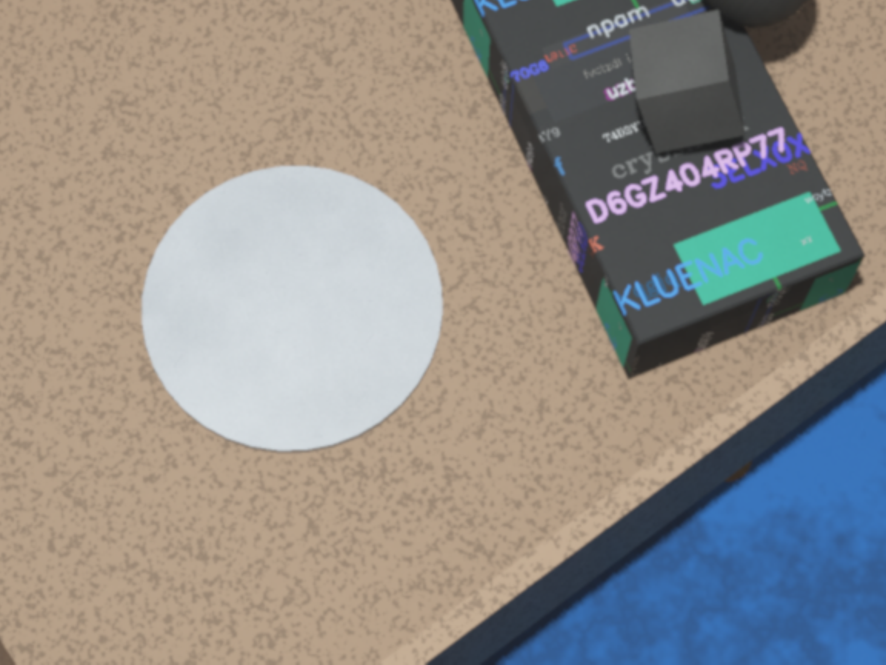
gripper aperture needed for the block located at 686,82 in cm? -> Roughly 3.1 cm.
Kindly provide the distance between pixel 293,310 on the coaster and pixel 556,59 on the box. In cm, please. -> About 12.1 cm.
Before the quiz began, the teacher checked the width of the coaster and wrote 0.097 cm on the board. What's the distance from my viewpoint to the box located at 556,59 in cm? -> It's 68.1 cm away.
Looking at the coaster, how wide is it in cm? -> That 0.097 cm doesn't fit this picture. I'd estimate 10.1 cm.
